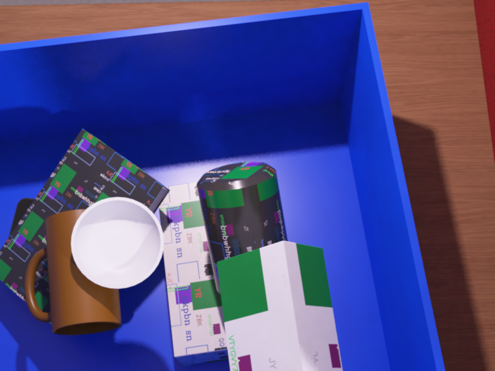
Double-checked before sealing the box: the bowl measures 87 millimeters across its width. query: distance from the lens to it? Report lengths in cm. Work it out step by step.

True size = 8.7 cm, as given
Endpoints: (84, 275), (150, 210)
Apparent size = sqrt((150 - 84)^2 + (275 - 210)^2) = 93 px
Focal length ≈ 880 px
Depth = focal length * true size / apparent size = 880 * 8.7 / 93 = 82.3 cm
